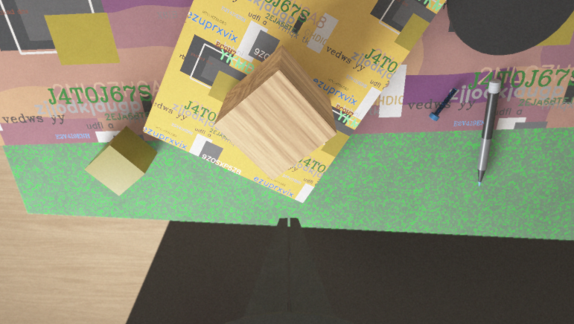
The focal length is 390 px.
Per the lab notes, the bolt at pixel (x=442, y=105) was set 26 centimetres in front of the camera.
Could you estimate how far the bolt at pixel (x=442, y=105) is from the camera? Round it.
That's given as 26 centimetres.
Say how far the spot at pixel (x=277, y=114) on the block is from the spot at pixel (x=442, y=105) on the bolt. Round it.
13 centimetres
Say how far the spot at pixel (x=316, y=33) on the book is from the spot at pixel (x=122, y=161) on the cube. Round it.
Straight line: 15 centimetres.
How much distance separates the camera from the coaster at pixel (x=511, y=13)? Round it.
The camera is 23 centimetres from the coaster at pixel (x=511, y=13).
